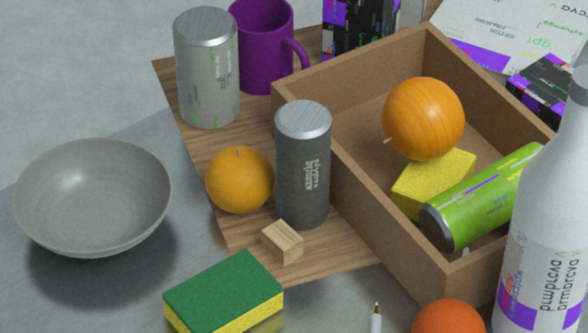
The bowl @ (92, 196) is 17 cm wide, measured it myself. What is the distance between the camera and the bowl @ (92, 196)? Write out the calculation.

Actual size = 17.0 cm (as stated)
Edge pixels: (12, 197), (172, 197)
Apparent size = 172 − 12 = 160 px
Focal length ≈ 1190 px
Distance from the camera = focal length × actual size / apparent size = 1190 × 17.0 / 160 = 126.4 cm
